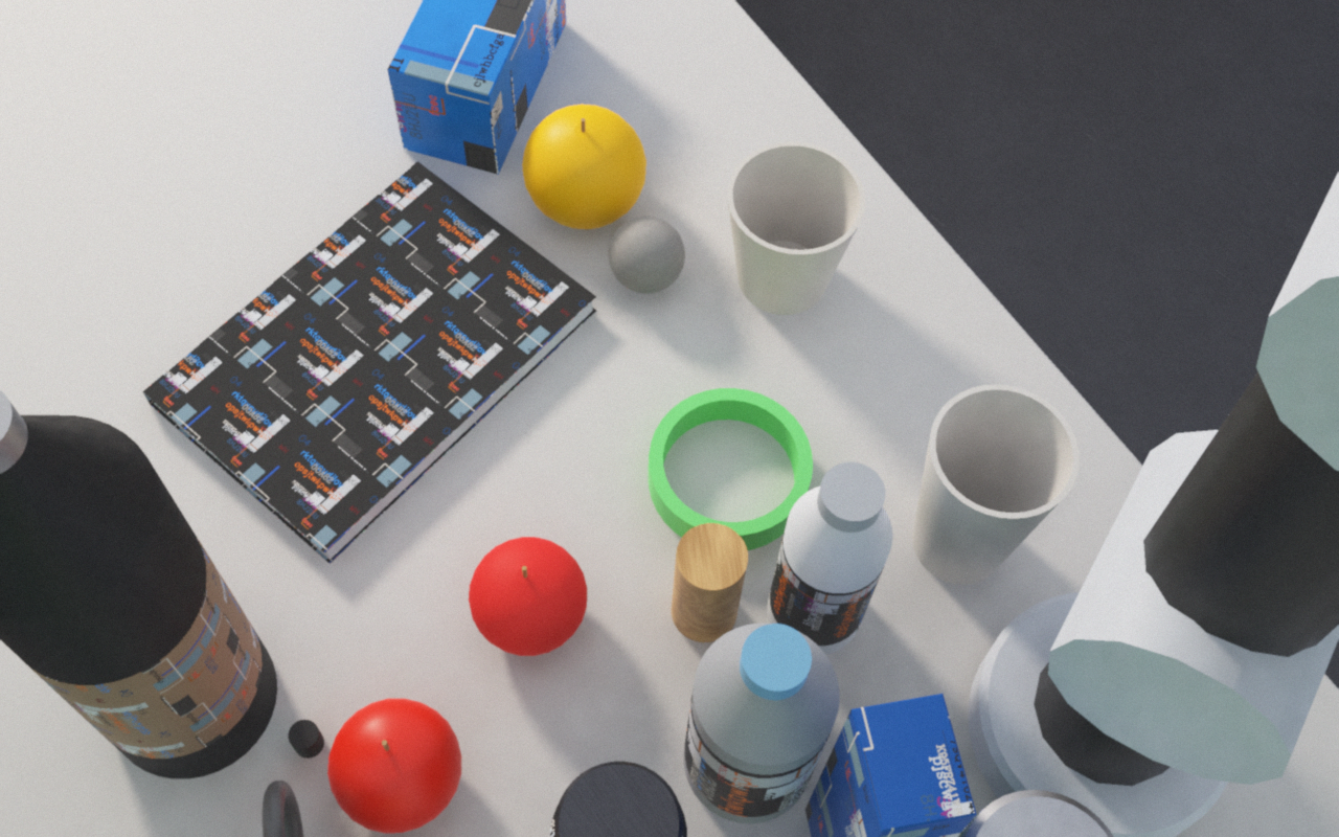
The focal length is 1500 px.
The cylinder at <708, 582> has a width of 3.4 cm.
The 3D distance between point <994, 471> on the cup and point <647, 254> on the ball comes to 23.5 cm.
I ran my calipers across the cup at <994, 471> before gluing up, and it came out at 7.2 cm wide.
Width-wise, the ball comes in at 4.5 cm.
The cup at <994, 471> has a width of 7.2 cm.
